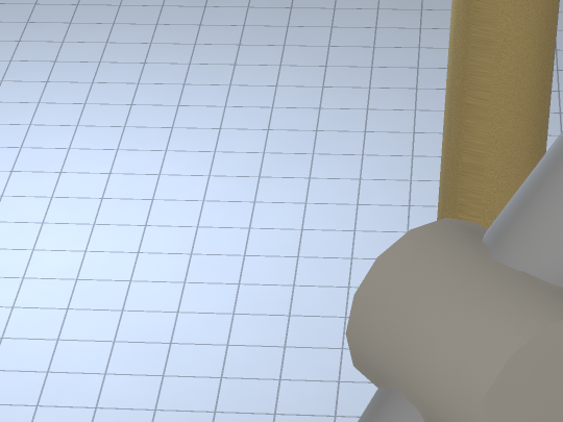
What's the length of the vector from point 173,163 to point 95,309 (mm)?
about 232 millimetres
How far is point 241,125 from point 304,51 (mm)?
about 155 millimetres
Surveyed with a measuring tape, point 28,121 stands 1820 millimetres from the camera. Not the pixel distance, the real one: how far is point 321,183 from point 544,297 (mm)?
about 1190 millimetres
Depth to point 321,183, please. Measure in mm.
about 1713 millimetres
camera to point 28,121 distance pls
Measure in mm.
1820 millimetres
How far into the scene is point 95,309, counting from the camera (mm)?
about 1554 millimetres
